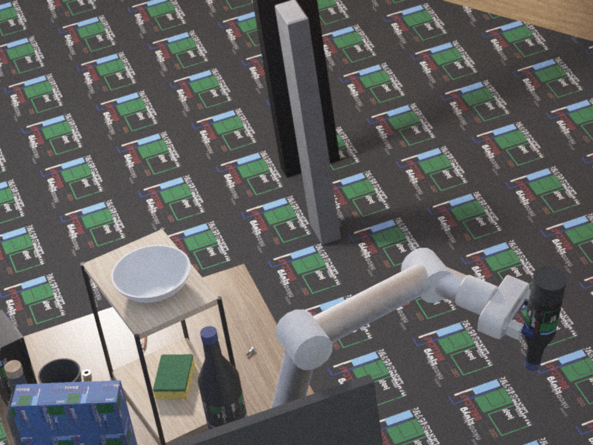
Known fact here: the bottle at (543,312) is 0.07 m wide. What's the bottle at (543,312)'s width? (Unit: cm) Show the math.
Physical size ≈ 7.0 cm (as stated)
Answer: 7.0 cm
